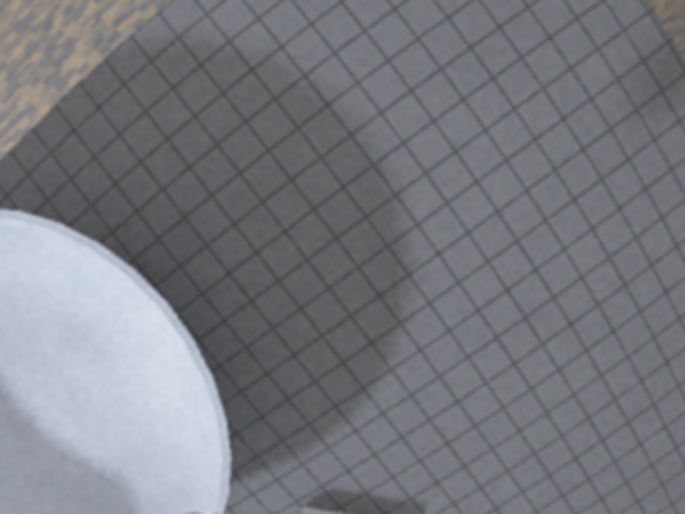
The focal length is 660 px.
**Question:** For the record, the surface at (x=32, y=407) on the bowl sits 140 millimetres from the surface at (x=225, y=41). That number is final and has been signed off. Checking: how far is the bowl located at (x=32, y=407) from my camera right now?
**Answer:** 209 millimetres

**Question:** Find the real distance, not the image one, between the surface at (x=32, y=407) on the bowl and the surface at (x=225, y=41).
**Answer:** 140 millimetres

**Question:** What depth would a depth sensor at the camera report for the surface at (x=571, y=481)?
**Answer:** 213 millimetres

